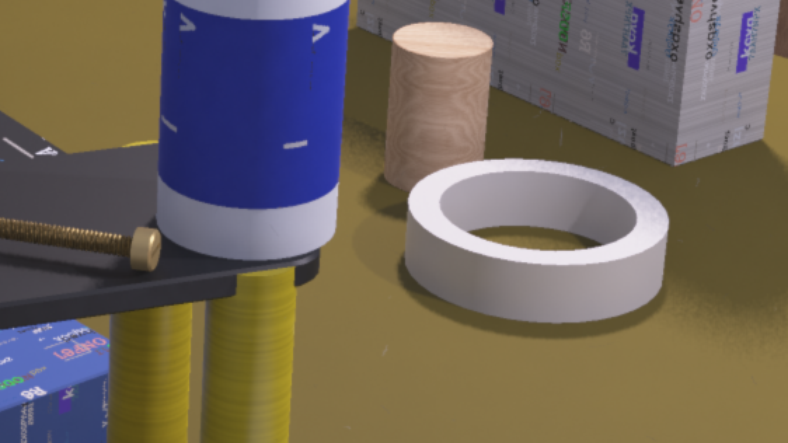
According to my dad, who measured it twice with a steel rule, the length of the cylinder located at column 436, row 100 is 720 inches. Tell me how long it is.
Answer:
I think there's been a mix-up: it looks like 2.5 inches, not 720 inches.
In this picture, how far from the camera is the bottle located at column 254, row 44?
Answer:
Roughly 28.3 inches.
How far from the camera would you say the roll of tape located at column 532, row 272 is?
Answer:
I'd say 40.3 inches.
